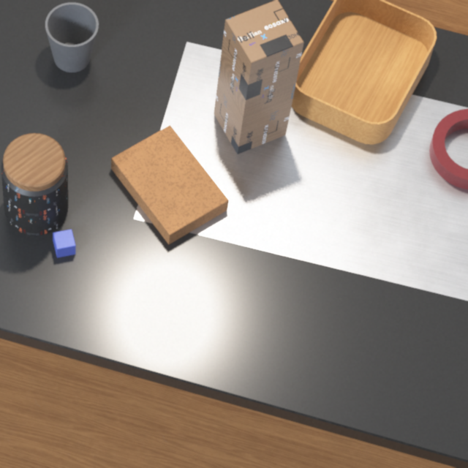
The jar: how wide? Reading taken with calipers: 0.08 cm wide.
It looks closer to 0.08 m, so I'd double-check that 0.08 cm.
